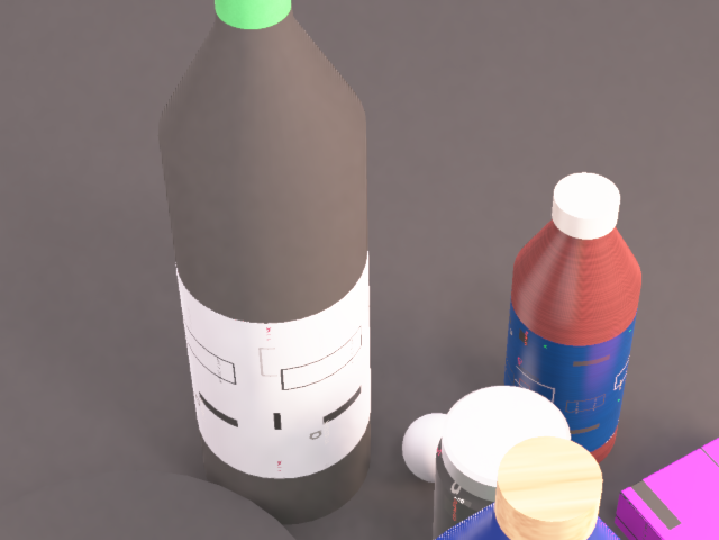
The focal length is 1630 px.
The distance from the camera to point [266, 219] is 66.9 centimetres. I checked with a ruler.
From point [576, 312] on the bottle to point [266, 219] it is 17.1 centimetres.
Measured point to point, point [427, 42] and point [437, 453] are 42.2 centimetres apart.
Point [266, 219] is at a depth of 66.9 centimetres.
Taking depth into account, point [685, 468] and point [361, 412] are 16.5 centimetres apart.
